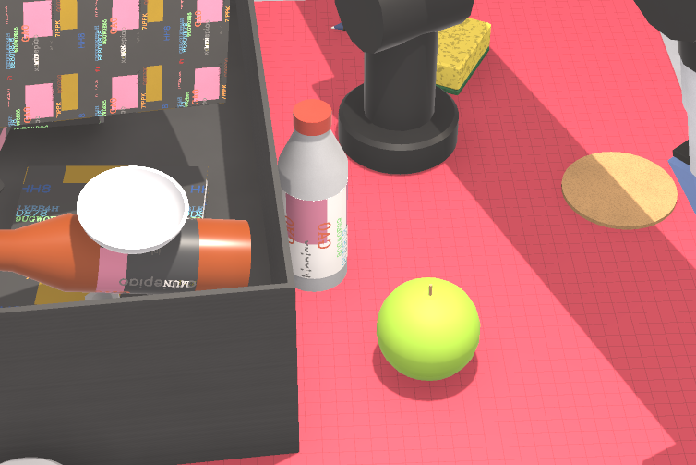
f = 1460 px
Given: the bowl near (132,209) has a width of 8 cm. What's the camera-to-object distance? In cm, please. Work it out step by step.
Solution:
Real size = 8.0 cm (from the question)
Opposite edges: (77, 209), (187, 209)
Size in the image = 187 - 77 = 110 px
Depth = focal length * real size / size in the image = 1460 * 8.0 / 110 = 106.2 cm
